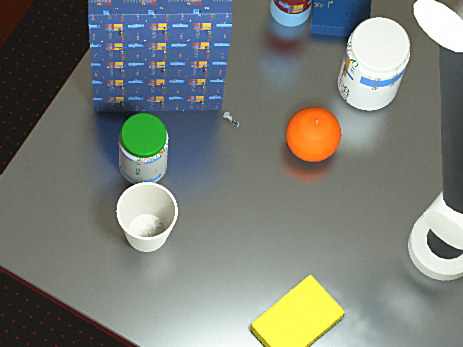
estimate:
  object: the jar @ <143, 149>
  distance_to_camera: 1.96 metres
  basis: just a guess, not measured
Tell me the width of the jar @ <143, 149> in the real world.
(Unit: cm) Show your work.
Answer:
Distance ≈ 221.2 cm
Endpoints: (119, 149), (167, 149)
Size in pixels = 167 − 119 = 48 px
Focal length ≈ 1610 px
Physical size = distance × size in pixels / focal length = 221.2 × 48 / 1610 = 6.6 cm
